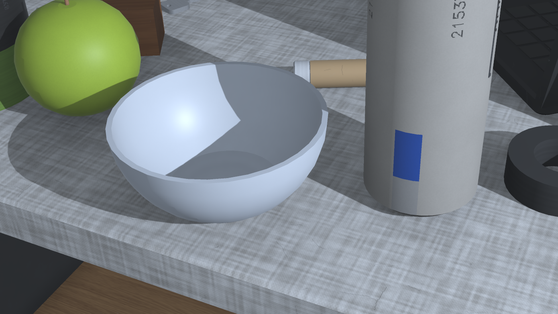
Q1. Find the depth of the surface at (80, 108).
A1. Around 0.49 m

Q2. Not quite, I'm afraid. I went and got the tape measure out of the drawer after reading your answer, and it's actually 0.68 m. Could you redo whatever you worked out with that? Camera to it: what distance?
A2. 0.68 m

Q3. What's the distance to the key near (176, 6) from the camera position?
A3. Around 0.887 m

